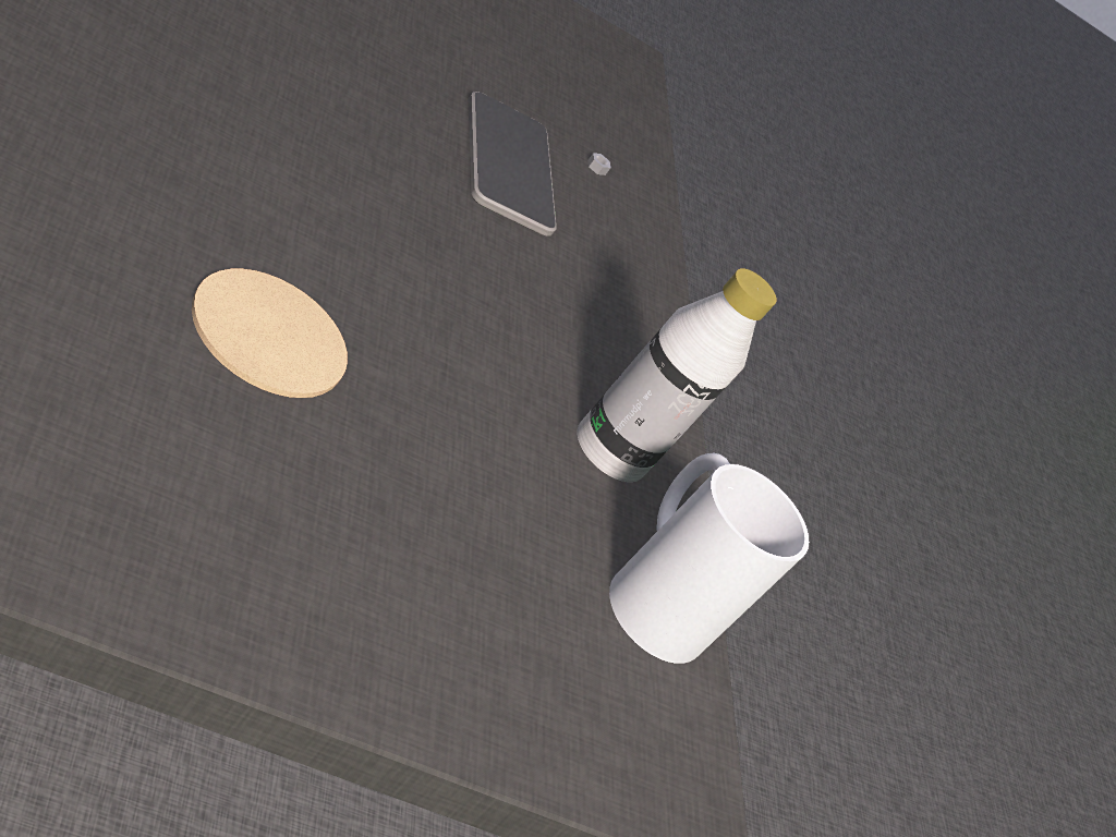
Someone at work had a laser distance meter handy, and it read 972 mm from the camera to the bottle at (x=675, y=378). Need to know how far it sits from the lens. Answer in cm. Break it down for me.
Distance from the camera = 97.2 cm (your figure)
No estimate is needed, so the answer is 97.2 cm.
